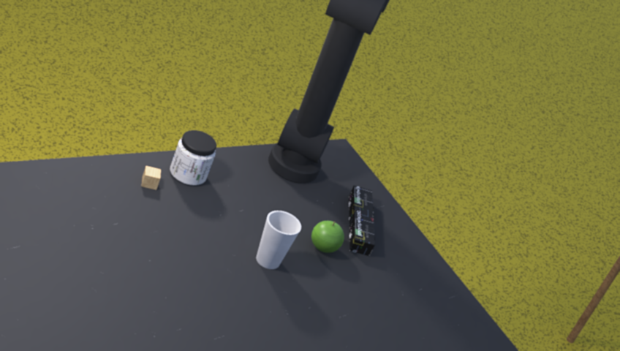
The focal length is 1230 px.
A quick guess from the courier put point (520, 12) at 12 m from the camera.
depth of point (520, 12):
6.49 m
